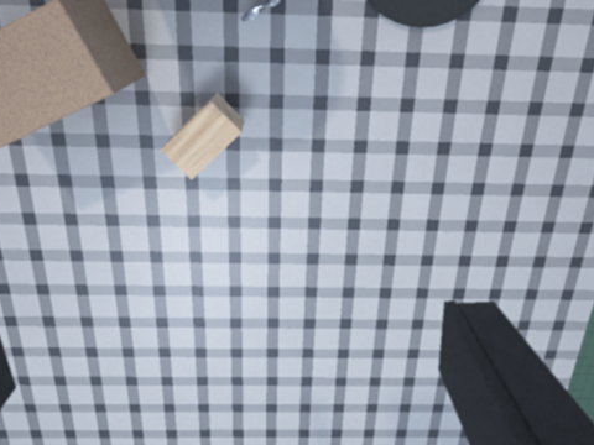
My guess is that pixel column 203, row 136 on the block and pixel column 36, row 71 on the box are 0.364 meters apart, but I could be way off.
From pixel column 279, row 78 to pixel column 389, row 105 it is 0.075 meters.
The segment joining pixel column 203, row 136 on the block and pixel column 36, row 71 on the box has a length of 0.095 meters.
